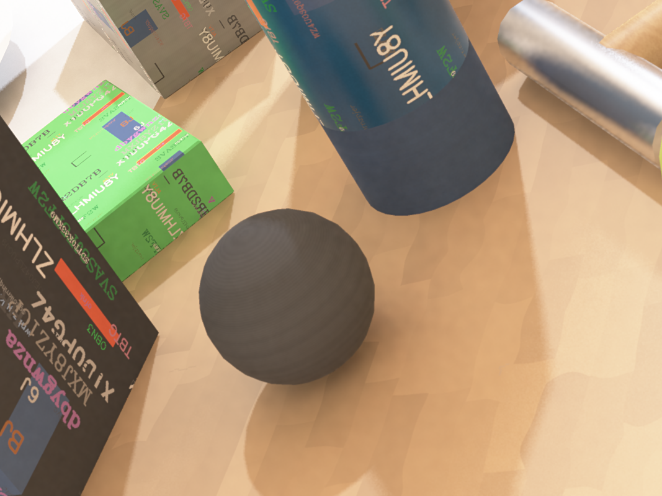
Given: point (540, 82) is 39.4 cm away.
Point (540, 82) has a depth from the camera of 39.4 cm.
